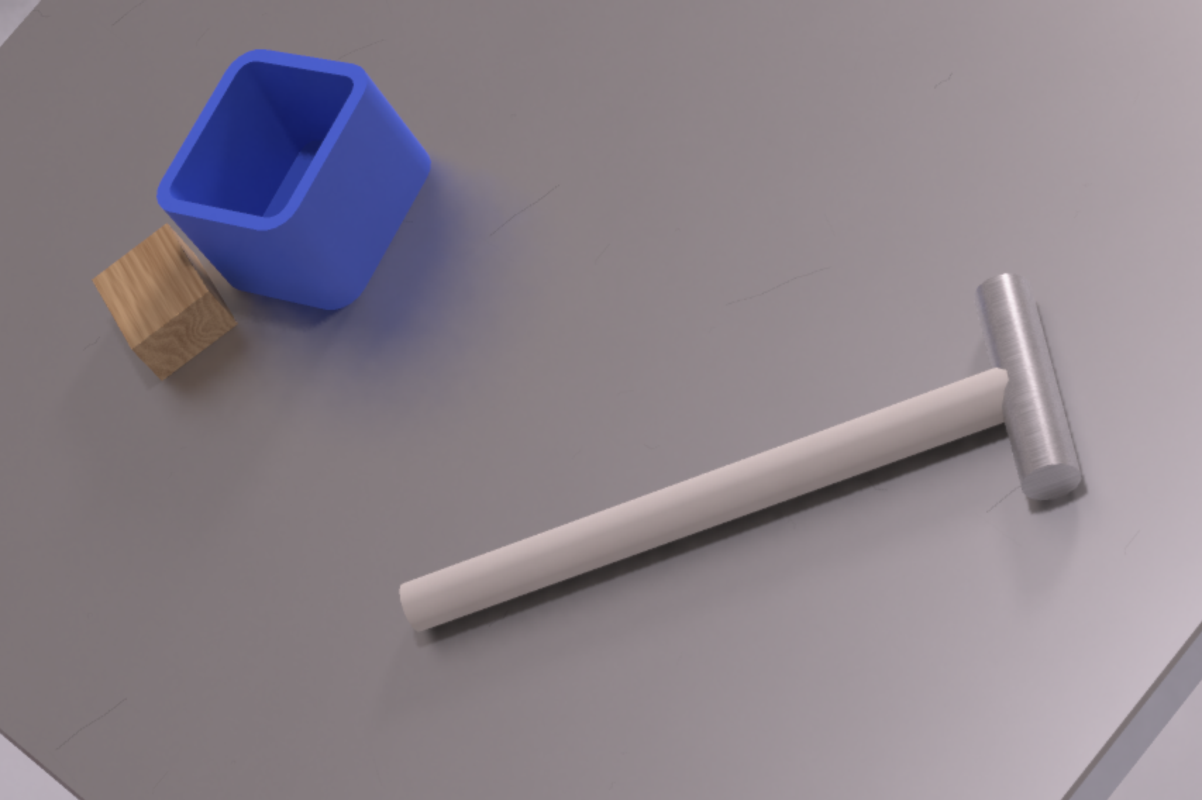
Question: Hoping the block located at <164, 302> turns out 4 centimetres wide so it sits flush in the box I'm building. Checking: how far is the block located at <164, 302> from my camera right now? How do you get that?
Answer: Physical span: about 5.5 cm
Edge pixels: (123, 333), (205, 271)
Apparent span = sqrt((205 - 123)^2 + (333 - 271)^2) = 103 px
Focal length: about 3140 px
Depth = focal length * physical span / apparent span = 3140 * 5.5 / 103 = 167.7 cm
